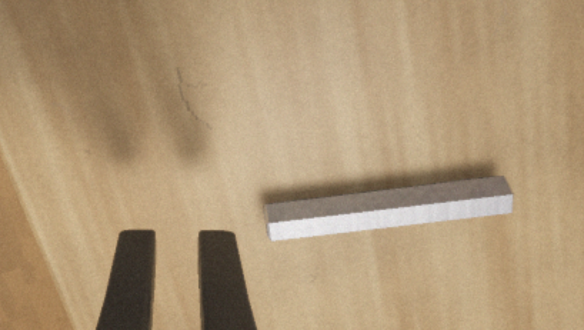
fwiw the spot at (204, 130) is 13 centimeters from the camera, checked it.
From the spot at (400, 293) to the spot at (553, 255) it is 3.7 centimeters.
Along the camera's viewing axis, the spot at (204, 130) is 13 centimeters out.
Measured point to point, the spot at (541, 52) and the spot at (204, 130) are 7.3 centimeters apart.
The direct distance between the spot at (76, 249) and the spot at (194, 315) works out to 3.6 centimeters.
